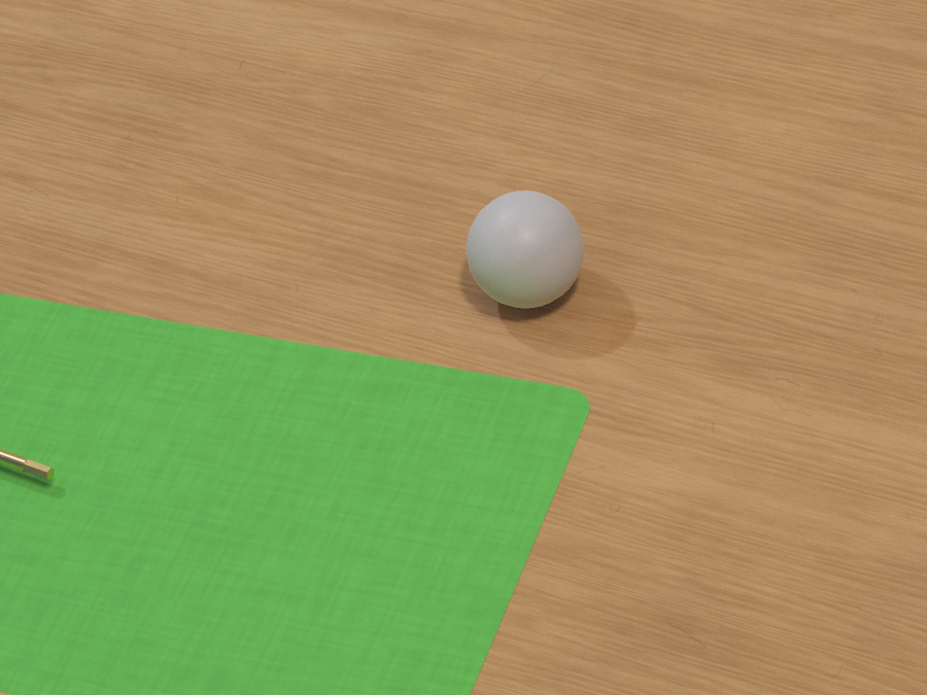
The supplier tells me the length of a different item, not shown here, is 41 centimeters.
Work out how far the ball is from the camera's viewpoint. Its depth is about 115 centimeters.
